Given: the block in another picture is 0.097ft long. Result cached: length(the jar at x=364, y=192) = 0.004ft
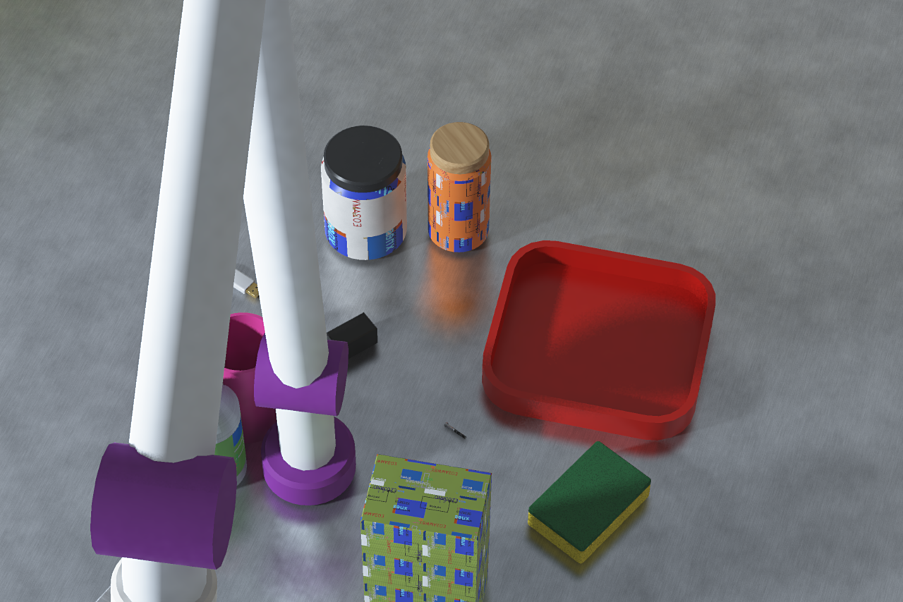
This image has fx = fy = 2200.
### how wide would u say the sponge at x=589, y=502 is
About 0.2ft.

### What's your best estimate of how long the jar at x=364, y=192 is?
That 0.004ft doesn't fit this picture. I'd estimate 0.4ft.

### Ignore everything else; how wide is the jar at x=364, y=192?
About 0.3ft.

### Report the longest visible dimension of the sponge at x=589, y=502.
About 0.3ft.

